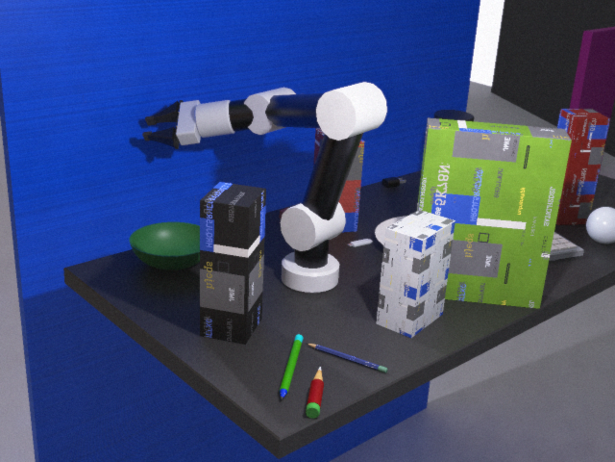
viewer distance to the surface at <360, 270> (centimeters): 132.6
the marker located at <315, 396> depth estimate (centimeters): 97.2
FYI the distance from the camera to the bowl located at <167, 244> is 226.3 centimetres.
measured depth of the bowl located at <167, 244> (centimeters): 226.3
